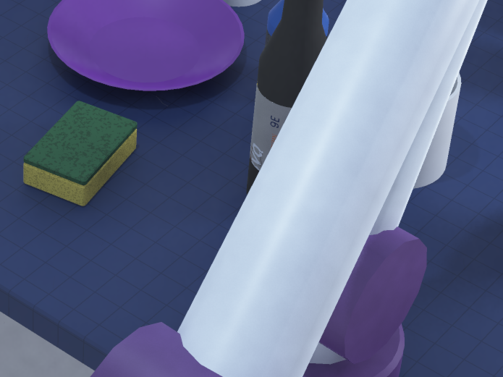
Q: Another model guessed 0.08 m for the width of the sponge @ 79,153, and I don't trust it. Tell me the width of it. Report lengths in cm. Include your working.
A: Depth ~ 154.5 cm
Opposite edges: (51, 127), (108, 177)
Span in the image = sqrt((108 - 51)**2 + (177 - 127)**2) = 76 px
Focal length ~ 1820 px
Physical span = depth * span in the image / focal length = 154.5 * 76 / 1820 = 6.5 cm
